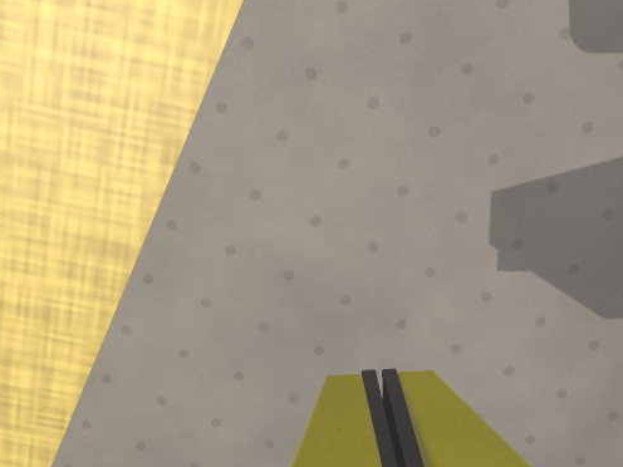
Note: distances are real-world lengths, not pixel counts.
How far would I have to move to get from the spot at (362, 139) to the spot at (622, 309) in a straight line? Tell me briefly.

approx 10.5 cm

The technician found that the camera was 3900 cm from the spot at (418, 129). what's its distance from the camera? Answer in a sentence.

Roughly 19.3 cm. The 3900 cm figure must have the wrong number or unit.

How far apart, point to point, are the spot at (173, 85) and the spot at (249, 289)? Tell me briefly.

approx 7 cm

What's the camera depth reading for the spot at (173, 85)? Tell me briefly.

Roughly 19.1 cm from the viewpoint.

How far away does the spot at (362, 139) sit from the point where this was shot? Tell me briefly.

Somewhere near 19.4 cm.

